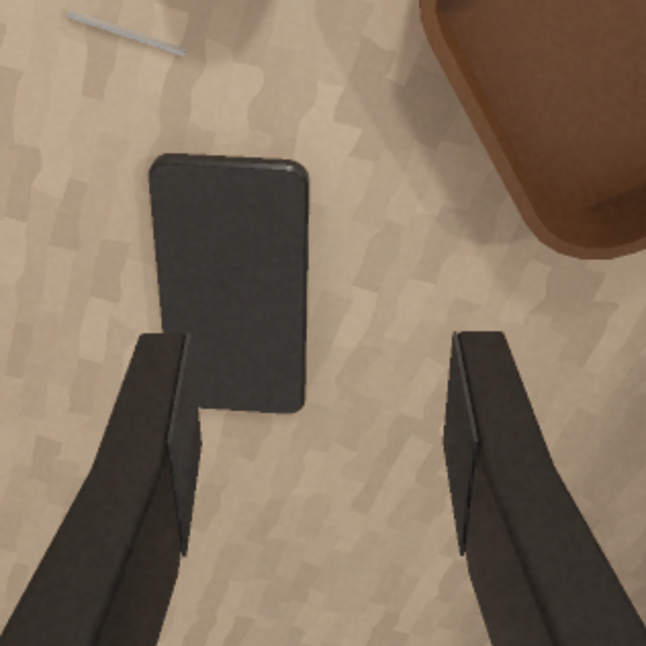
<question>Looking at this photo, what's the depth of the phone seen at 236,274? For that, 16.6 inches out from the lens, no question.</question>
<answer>Measured from the camera, the phone seen at 236,274 is 16.6 inches away.</answer>
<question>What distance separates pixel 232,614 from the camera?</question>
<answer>The distance between the lens and pixel 232,614 is 23.3 inches.</answer>
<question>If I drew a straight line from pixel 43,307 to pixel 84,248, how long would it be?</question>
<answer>The segment joining pixel 43,307 and pixel 84,248 has a length of 1.7 inches.</answer>
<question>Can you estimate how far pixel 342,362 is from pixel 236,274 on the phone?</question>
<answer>The vector from pixel 236,274 on the phone to pixel 342,362 has a length of 2.9 inches.</answer>
